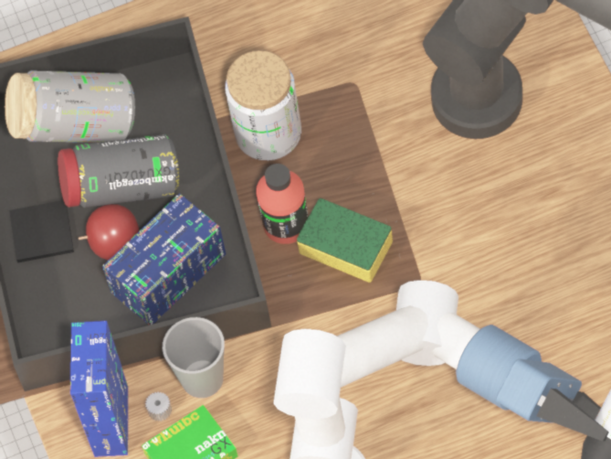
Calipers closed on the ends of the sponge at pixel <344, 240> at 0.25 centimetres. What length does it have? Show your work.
0.25 centimetres can't be right, so I'll go by the picture.
Depth ≈ 327.9 cm
Edges: (305, 223), (383, 255)
Apparent span = √((383 - 305)² + (255 - 223)²) = 84 px
Focal length ≈ 2760 px
Real span = depth × apparent span / focal length = 327.9 × 84 / 2760 = 10.0 cm
